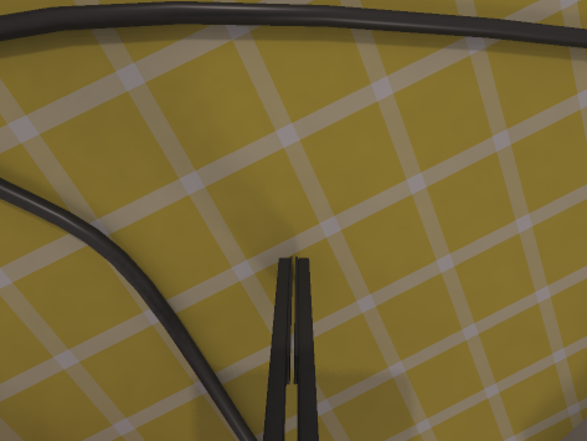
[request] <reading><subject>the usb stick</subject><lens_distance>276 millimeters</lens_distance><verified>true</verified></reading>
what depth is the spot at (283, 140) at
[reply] 82 millimeters
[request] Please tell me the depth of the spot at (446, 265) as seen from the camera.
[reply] 98 millimeters
